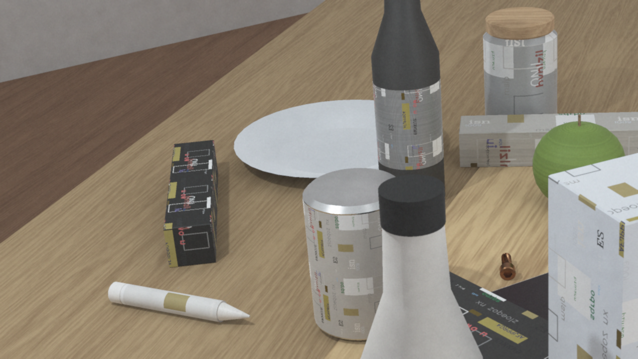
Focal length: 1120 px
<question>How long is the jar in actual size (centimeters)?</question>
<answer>11 cm</answer>
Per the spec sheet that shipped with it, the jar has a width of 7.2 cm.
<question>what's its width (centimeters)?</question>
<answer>7.2 cm</answer>
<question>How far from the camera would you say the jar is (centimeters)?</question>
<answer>109.6 cm</answer>
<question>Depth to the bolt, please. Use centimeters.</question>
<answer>87.6 cm</answer>
